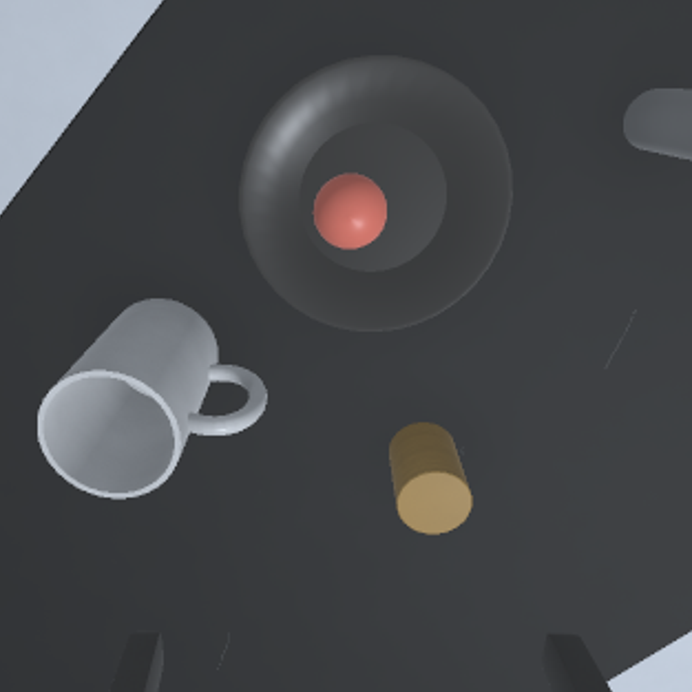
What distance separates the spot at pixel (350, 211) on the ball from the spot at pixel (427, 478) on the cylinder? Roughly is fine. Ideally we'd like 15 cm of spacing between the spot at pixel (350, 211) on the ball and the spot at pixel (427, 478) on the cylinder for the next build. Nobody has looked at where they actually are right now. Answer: around 16 cm
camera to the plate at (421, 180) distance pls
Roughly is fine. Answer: around 38 cm
